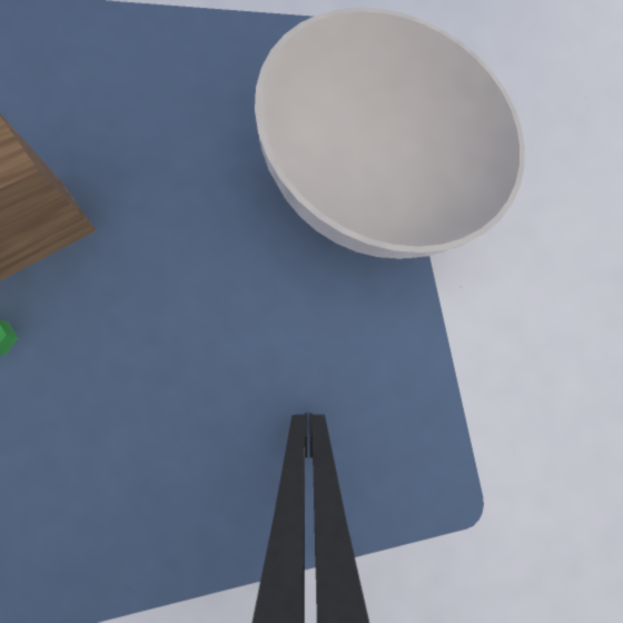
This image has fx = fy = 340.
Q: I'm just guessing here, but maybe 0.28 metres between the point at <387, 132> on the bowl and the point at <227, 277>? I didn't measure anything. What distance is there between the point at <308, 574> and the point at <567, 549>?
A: 0.146 metres
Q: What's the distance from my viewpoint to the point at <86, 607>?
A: 0.146 metres
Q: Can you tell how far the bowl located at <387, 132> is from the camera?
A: 0.225 metres
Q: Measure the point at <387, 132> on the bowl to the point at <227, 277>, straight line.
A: 0.144 metres
